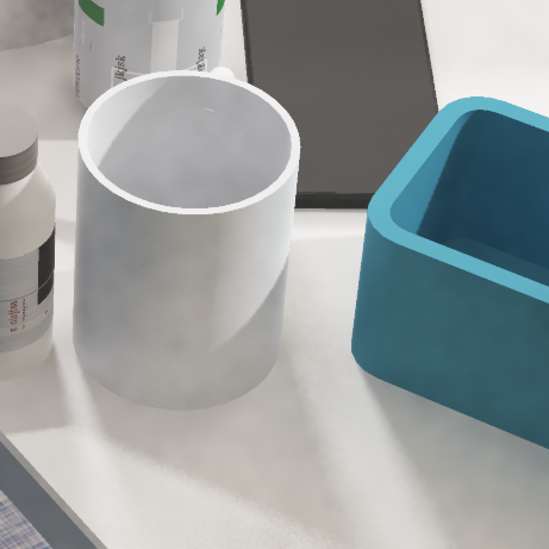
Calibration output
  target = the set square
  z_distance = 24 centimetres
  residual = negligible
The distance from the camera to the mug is 100 centimetres.
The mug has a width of 8 centimetres.
